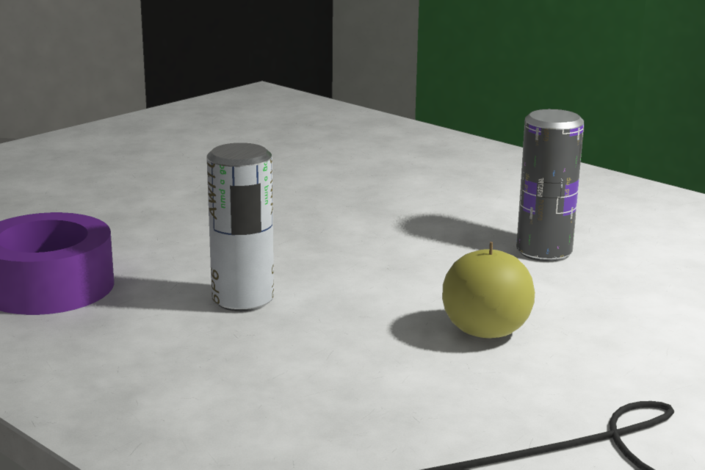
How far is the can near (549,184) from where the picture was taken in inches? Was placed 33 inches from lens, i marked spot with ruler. 33 inches.
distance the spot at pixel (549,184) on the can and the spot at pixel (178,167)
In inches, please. 14.5 inches.
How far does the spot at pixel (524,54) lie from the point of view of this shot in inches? 72.7 inches.
